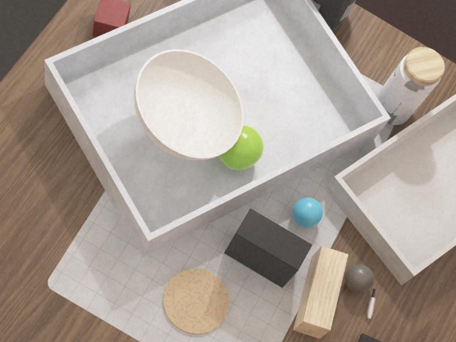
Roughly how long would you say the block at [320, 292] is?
Looks like 0.4 feet.
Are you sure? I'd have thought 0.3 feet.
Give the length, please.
Looks like 0.4 feet.
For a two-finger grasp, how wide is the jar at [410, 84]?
Looks like 0.2 feet.
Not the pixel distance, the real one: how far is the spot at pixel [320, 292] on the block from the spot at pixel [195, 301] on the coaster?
Just about 0.6 feet.
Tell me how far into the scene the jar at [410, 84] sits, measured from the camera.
It's about 4.2 feet away.
